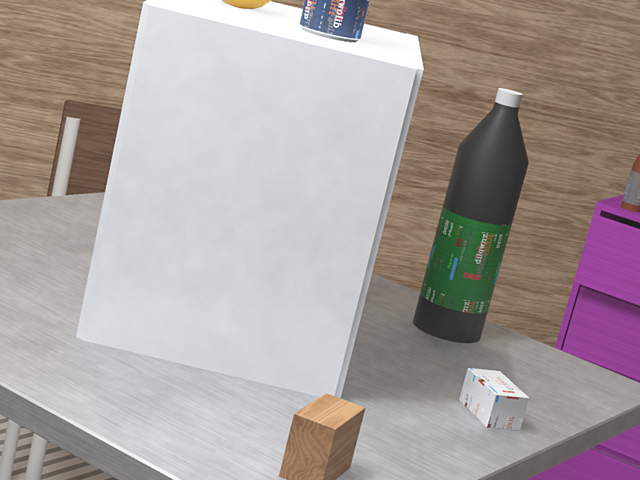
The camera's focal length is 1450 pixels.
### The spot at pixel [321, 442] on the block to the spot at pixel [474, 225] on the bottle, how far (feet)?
A straight line from the spot at pixel [321, 442] on the block to the spot at pixel [474, 225] on the bottle would be 1.8 feet long.

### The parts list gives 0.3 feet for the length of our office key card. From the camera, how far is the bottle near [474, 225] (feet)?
The range from the camera to the bottle near [474, 225] is 5.7 feet.

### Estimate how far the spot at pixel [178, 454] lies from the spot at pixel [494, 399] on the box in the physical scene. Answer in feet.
From the spot at pixel [494, 399] on the box to the spot at pixel [178, 454] it is 1.3 feet.

